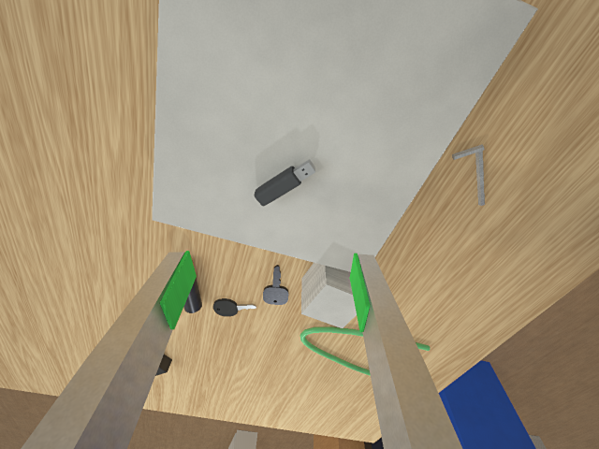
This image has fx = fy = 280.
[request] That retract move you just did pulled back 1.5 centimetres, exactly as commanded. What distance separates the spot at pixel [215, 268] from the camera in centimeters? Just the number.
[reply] 27.9
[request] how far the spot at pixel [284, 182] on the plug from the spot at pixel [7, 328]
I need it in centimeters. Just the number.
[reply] 41.4
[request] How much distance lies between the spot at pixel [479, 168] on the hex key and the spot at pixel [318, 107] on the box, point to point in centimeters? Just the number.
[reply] 13.2
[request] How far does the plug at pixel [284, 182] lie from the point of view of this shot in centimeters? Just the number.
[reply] 18
